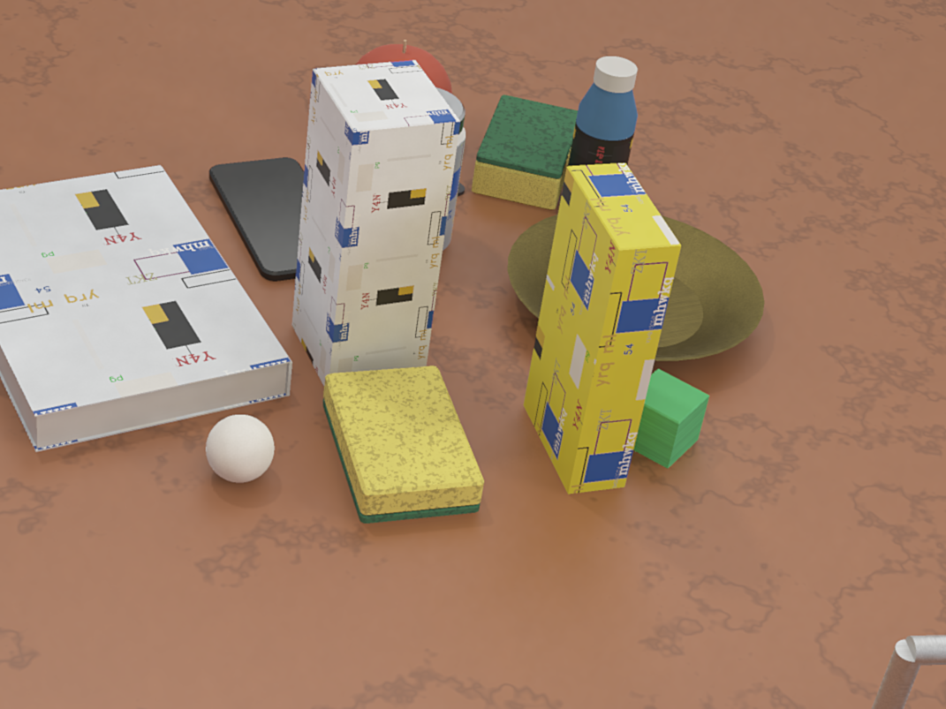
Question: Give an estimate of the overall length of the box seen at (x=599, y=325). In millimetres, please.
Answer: 200 mm

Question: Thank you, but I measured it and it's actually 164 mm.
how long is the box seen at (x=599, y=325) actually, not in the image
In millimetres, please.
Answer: 164 mm

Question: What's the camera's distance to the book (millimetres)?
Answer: 933 mm

